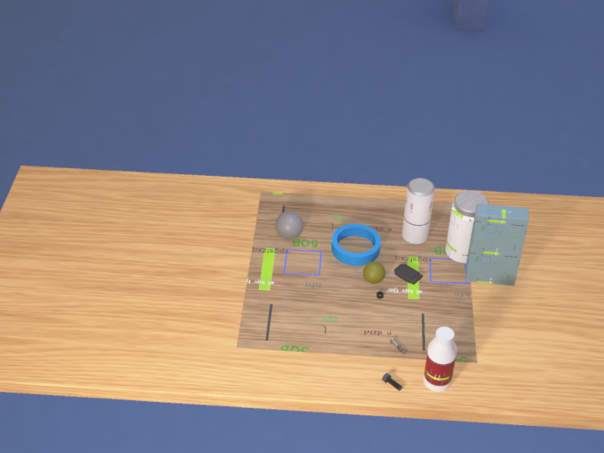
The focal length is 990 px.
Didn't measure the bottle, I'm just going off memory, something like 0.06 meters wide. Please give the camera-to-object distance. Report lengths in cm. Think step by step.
Physical span ≈ 4.8 cm
Opposite edges: (426, 356), (454, 361)
Span in the image = √((454 - 426)² + (361 - 356)²) = 28 px
Depth = focal length · physical span / span in the image = 990 · 4.8 / 28 = 169.7 cm
